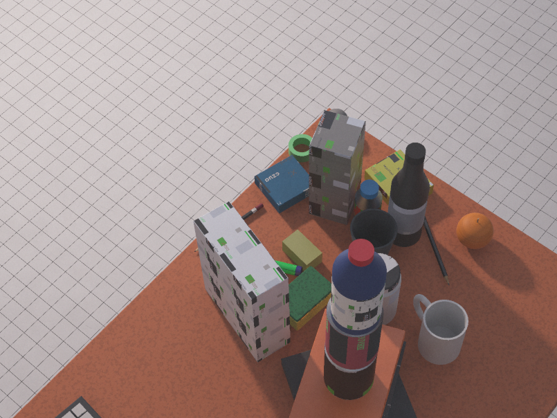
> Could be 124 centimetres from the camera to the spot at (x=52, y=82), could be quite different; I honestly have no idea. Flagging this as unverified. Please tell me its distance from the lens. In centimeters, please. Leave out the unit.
293
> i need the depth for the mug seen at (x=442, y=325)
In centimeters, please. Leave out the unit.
163
